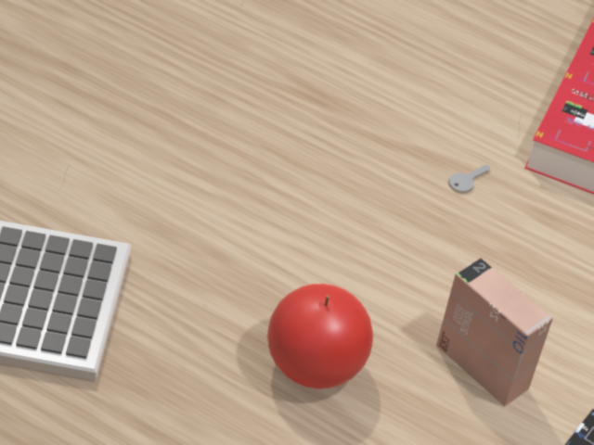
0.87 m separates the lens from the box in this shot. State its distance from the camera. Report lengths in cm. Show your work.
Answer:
Depth = 87.0 cm (from the question)
No estimate is needed, so the answer is 87.0 cm.
